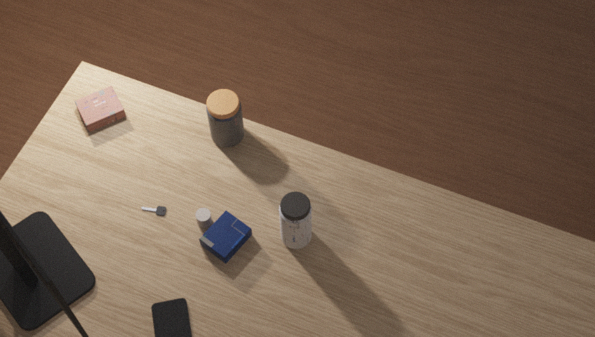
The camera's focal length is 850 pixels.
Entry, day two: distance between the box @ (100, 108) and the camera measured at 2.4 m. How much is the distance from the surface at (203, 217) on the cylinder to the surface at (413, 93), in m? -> Approximately 1.67 m.
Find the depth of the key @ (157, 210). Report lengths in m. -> Approximately 2.27 m.
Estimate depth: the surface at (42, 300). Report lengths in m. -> Approximately 2.14 m.
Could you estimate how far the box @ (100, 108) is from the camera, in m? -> 2.4 m.
